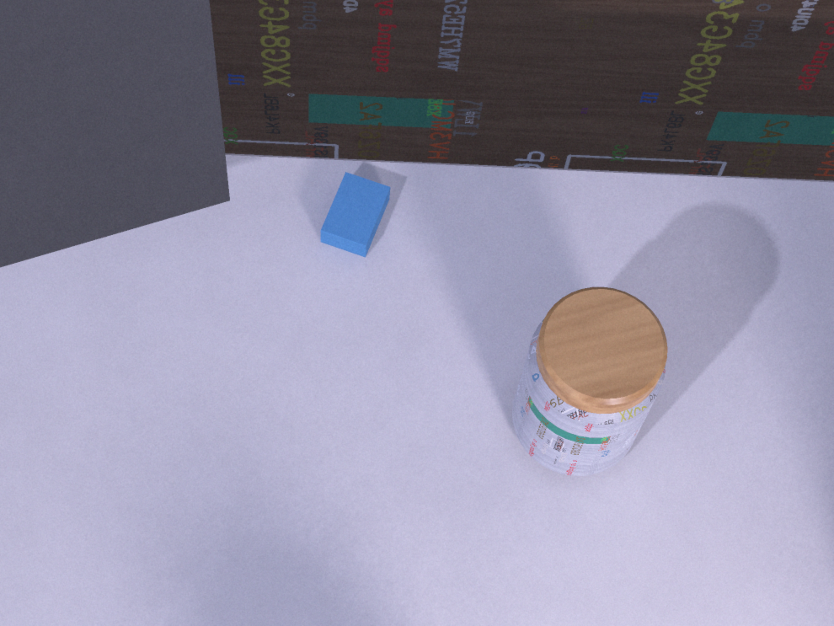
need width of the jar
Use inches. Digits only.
2.3

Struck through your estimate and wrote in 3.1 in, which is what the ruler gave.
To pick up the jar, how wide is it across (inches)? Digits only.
3.1

